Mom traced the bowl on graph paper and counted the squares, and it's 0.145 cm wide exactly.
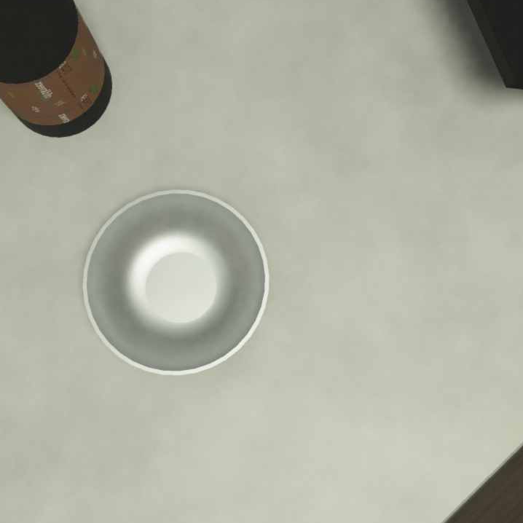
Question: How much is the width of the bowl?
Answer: It looks closer to 0.145 m, so I'd double-check that 0.145 cm.

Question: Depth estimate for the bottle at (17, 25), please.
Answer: about 0.803 m

